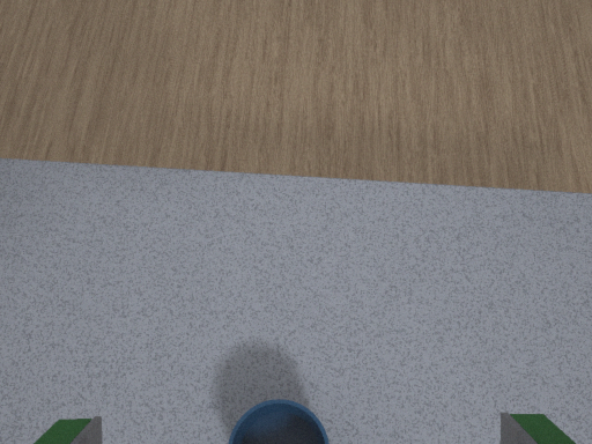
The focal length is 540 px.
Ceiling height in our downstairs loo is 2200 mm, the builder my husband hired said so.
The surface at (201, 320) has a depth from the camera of 518 mm.
